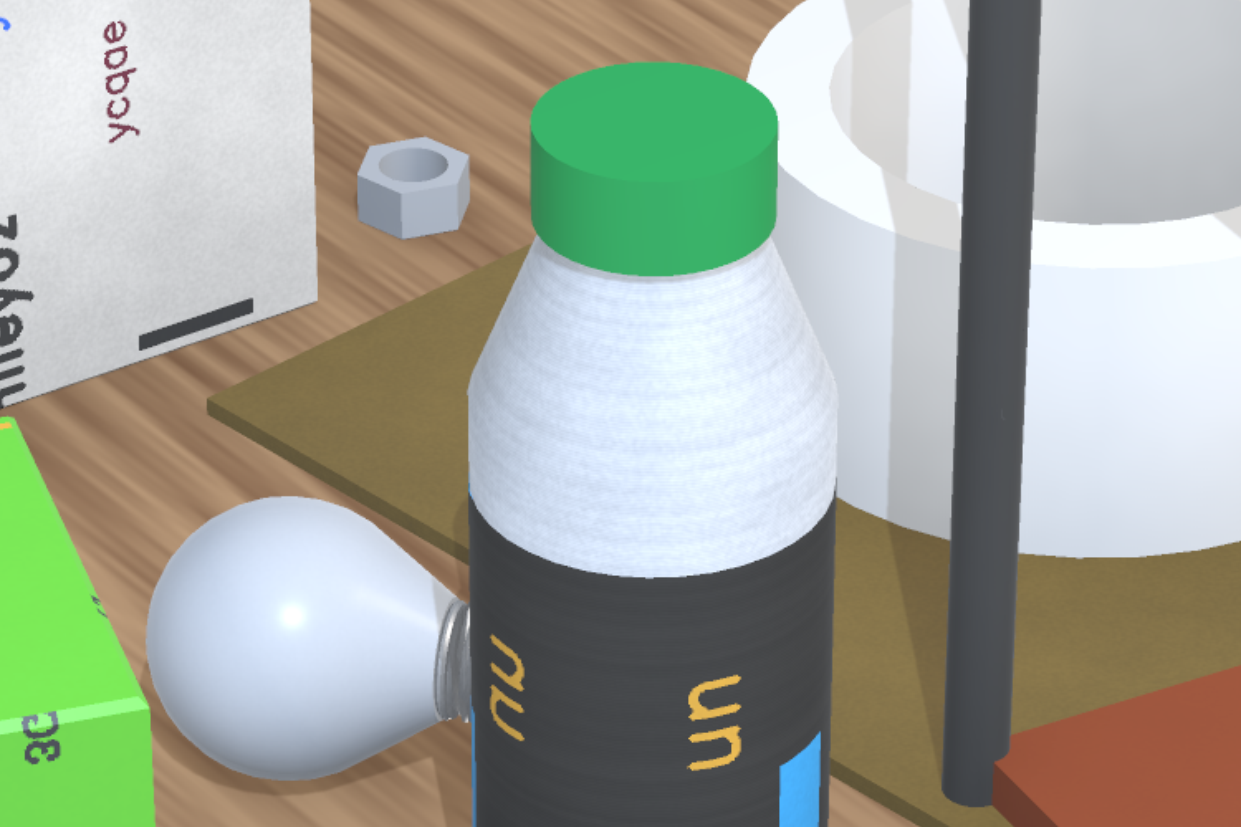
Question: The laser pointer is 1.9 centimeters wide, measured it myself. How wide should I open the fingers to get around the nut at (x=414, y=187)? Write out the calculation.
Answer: Distance from the camera ≈ 100.2 cm
Opposite edges: (358, 188), (469, 188)
Apparent size = 469 - 358 = 111 px
Focal length ≈ 6420 px
Physical size = distance from the camera · apparent size / focal length = 100.2 · 111 / 6420 = 1.7 cm
